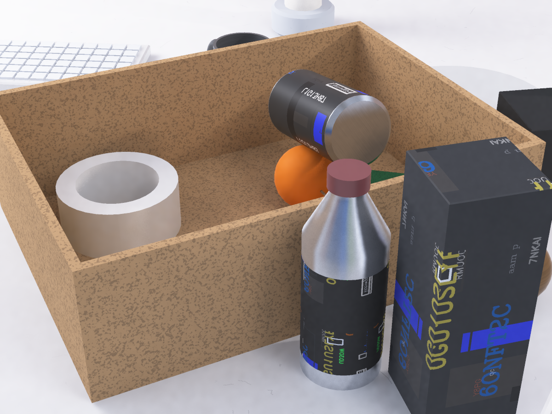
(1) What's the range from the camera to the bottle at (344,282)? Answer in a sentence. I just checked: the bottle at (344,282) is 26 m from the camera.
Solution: Roughly 25.6 in. The 26 m figure must have the wrong number or unit.
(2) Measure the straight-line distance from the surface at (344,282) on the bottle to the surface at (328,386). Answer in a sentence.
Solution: It comes to 3.9 in.
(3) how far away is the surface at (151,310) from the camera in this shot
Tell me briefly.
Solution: About 26.6 in.
